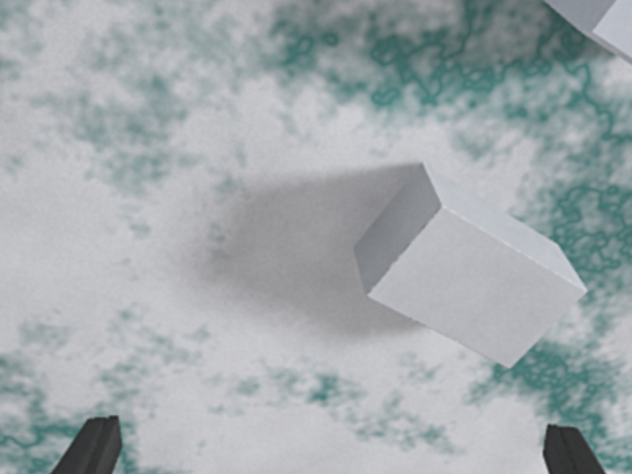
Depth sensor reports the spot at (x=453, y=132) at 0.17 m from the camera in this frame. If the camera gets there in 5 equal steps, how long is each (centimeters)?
3.4 centimetres
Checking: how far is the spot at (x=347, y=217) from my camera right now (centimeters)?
17.9 centimetres
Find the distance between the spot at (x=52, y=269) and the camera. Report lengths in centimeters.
17.9 centimetres
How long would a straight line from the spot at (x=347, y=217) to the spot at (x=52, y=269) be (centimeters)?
6.7 centimetres
